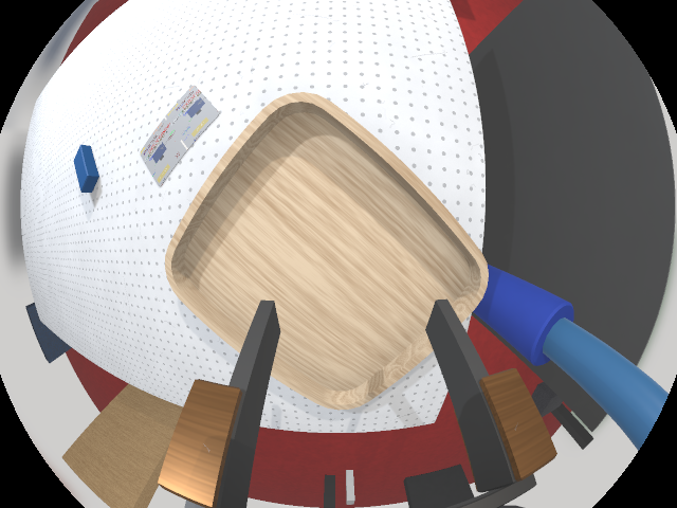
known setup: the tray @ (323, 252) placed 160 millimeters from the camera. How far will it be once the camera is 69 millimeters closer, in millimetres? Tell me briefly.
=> It works out to 91 millimeters.
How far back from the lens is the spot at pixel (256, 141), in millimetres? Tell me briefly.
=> The depth is 137 millimeters.
